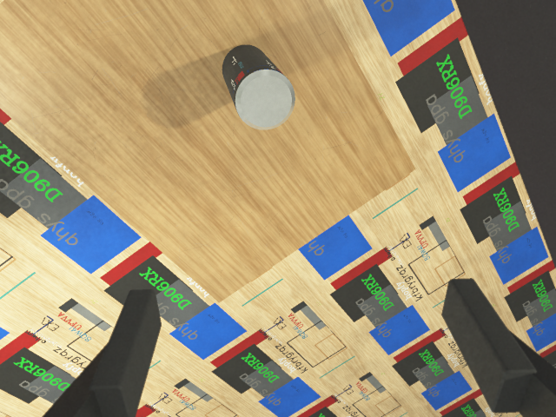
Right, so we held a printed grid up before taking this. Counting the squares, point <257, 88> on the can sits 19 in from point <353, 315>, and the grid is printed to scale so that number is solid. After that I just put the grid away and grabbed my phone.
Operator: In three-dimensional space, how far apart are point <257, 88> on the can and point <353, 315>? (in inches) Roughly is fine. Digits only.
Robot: 19
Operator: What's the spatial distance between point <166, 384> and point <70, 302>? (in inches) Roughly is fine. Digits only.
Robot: 9
